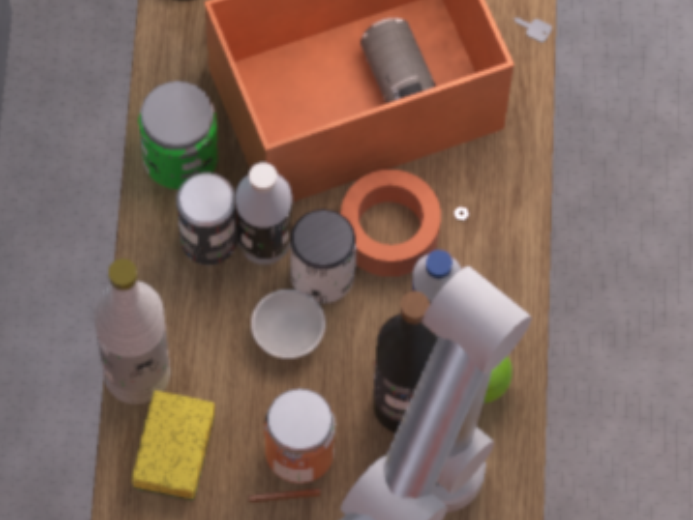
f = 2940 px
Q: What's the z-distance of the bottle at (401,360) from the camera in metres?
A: 3.14 meters
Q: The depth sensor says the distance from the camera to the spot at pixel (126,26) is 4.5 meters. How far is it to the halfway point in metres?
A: 2.25 meters
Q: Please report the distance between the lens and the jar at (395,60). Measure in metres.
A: 3.4 meters
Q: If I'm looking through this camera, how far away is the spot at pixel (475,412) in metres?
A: 3.06 meters
